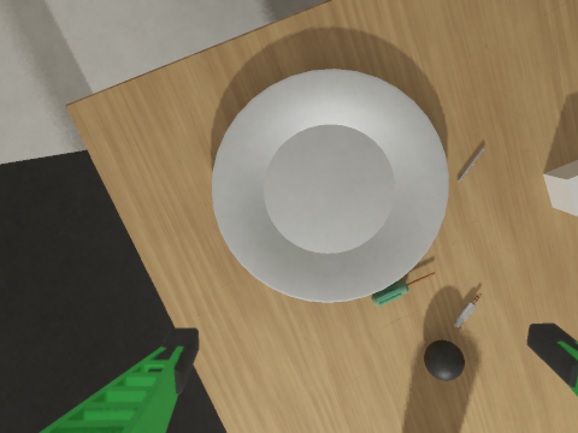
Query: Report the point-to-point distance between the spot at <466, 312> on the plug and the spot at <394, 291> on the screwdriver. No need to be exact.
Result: approx. 0.09 meters
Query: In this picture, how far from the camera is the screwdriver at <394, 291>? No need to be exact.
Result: approx. 0.42 meters
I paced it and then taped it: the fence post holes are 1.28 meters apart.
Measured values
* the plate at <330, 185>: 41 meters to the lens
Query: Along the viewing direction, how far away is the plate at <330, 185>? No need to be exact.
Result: 41 meters can't be right. It looks like about 0.41 meters.
